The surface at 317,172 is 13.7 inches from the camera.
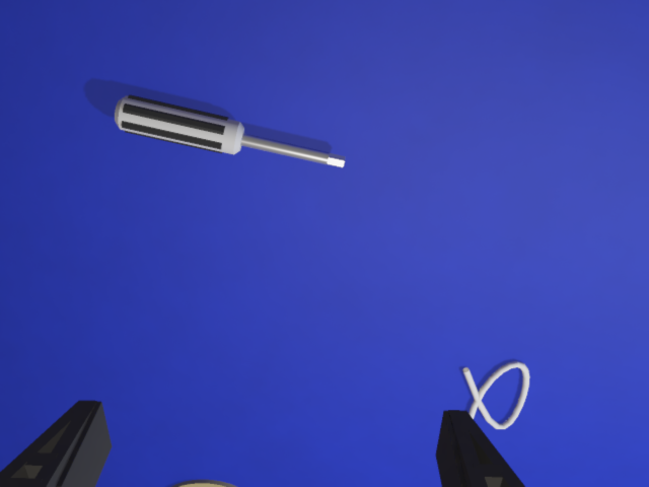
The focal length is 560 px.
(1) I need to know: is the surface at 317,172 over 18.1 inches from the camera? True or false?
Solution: False
